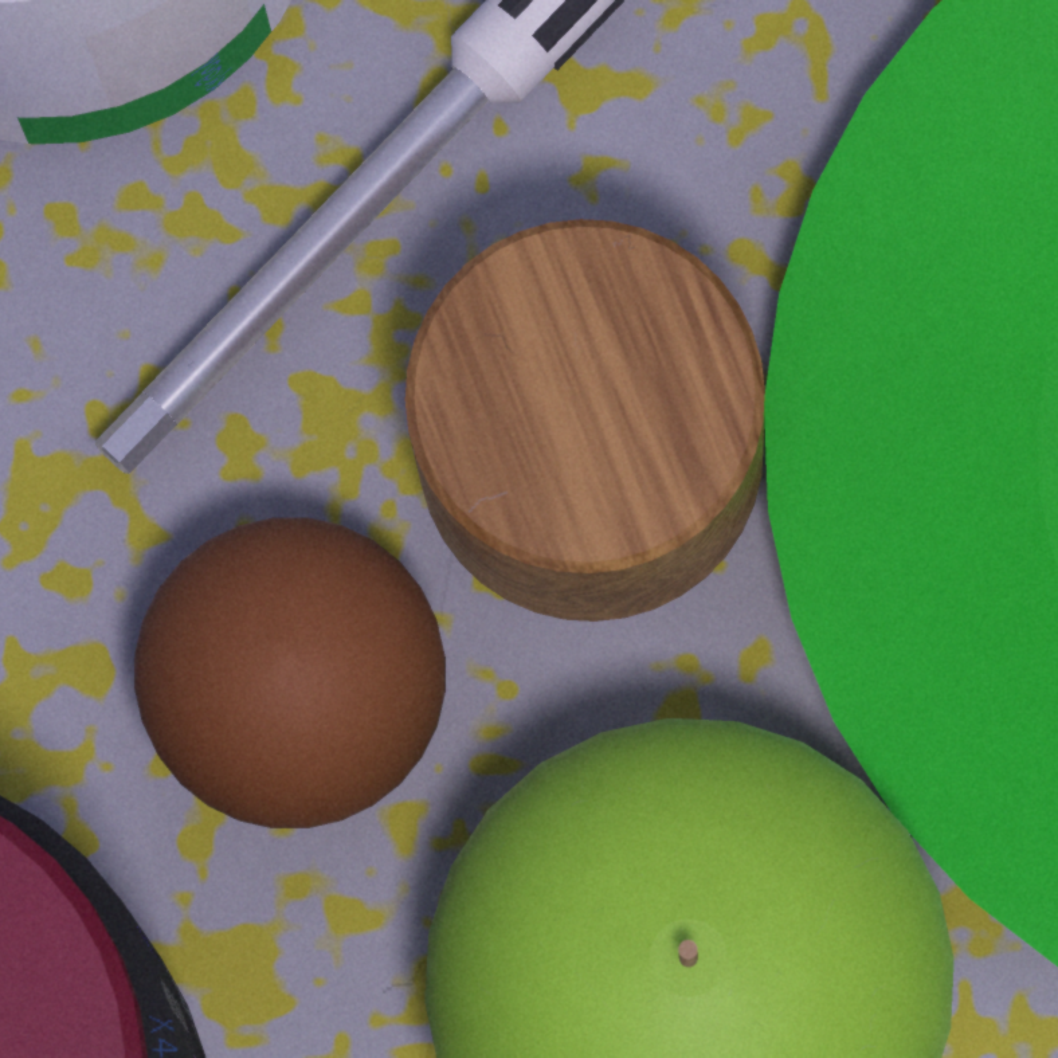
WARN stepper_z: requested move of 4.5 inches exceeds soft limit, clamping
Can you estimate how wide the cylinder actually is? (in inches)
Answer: Close to 1.9 inches.
